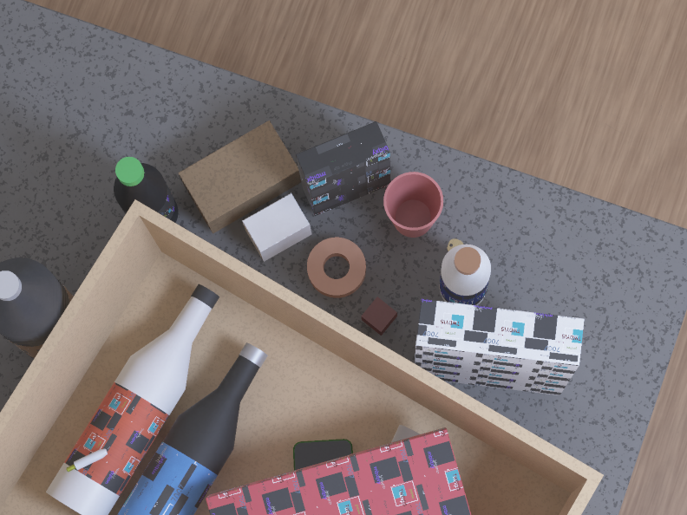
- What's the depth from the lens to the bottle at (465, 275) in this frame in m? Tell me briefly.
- The bottle at (465, 275) sits about 2.3 m away.
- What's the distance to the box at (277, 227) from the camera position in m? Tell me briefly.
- The depth is 2.41 m.
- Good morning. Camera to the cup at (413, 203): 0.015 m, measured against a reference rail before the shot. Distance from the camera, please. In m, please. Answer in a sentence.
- About 2.47 m, going by the photo. Is 0.015 m a typo?
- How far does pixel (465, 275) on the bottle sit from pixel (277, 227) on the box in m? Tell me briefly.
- Looks like 0.25 m.
